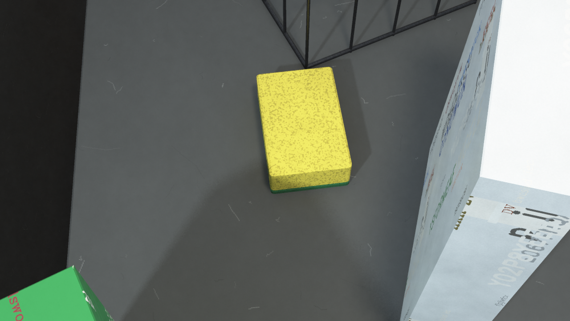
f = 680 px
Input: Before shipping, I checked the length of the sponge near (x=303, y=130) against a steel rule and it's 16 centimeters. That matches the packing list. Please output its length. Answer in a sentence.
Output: I'll go with the given 16 centimeters.
